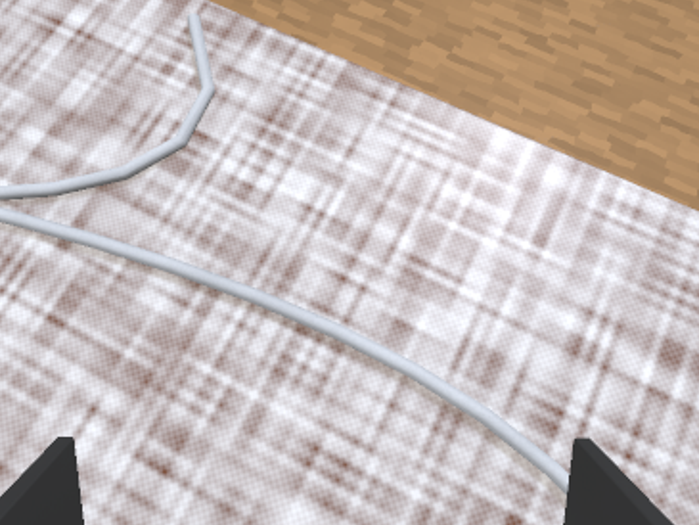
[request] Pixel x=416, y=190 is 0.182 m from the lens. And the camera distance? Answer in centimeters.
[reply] In camera coordinates, pixel x=416, y=190 has a depth of 18.2 cm.
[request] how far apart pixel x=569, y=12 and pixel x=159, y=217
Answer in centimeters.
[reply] The vector from pixel x=569, y=12 to pixel x=159, y=217 has a length of 128.2 cm.
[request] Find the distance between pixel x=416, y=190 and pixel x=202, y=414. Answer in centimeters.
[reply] The segment joining pixel x=416, y=190 and pixel x=202, y=414 has a length of 10.3 cm.
